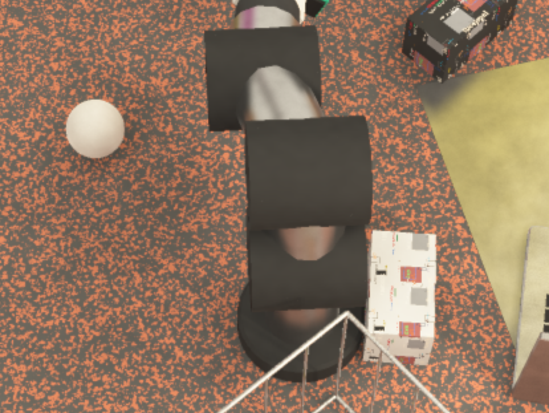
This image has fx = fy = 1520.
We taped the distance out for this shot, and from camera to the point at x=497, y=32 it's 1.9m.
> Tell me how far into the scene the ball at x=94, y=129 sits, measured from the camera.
1.75m
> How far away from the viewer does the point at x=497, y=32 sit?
1.9m
